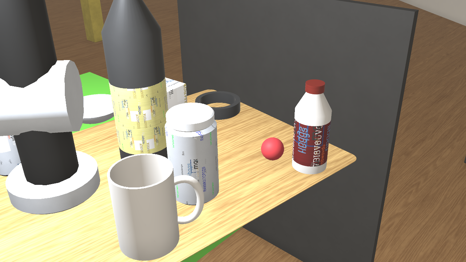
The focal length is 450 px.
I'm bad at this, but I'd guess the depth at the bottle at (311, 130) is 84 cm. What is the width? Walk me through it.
Distance from the camera: about 70.8 cm
Opposite edges: (294, 125), (329, 127)
Size in pixels = sqrt((329 - 294)^2 + (127 - 125)^2) = 35 px
True size = distance from the camera * size in pixels / focal length = 70.8 * 35 / 450 = 5.5 cm
